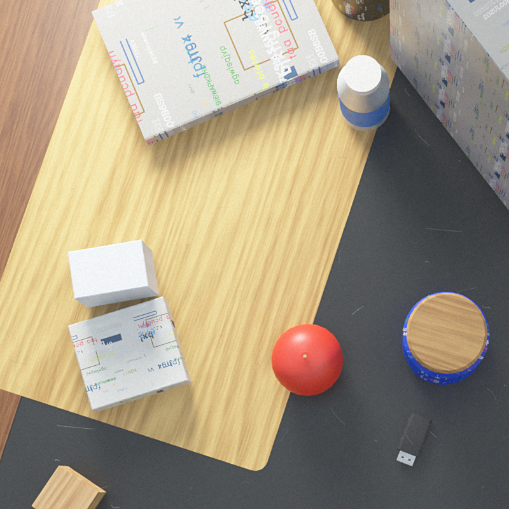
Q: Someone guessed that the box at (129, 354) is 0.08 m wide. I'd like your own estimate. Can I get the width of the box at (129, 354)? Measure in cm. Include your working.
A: Depth ≈ 142.0 cm
Endpoints: (80, 369), (178, 339)
Size in the image = √((178 − 80)² + (369 − 339)²) = 102 px
Focal length ≈ 1700 px
True size = depth × size in the image / focal length = 142.0 × 102 / 1700 = 8.5 cm
